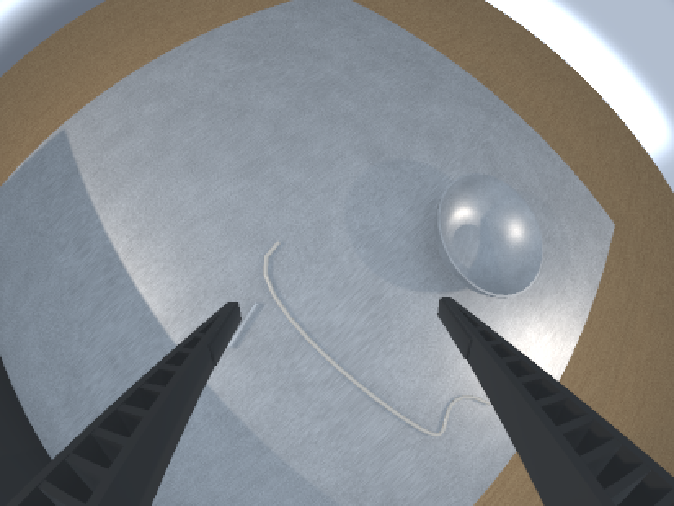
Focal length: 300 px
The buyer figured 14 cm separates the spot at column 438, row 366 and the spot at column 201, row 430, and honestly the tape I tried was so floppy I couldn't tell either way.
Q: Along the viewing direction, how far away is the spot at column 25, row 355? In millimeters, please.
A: 282
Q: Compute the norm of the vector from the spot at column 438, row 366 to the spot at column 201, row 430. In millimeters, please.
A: 322
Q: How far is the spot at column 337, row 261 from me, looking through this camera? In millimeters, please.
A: 404
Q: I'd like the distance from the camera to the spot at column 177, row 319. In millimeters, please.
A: 351
